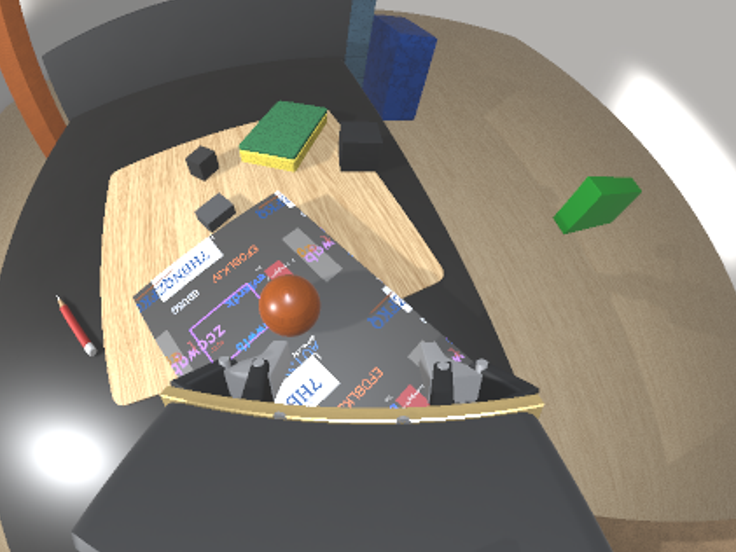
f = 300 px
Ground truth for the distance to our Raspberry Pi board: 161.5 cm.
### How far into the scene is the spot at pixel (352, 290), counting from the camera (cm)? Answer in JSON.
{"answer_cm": 21.8}

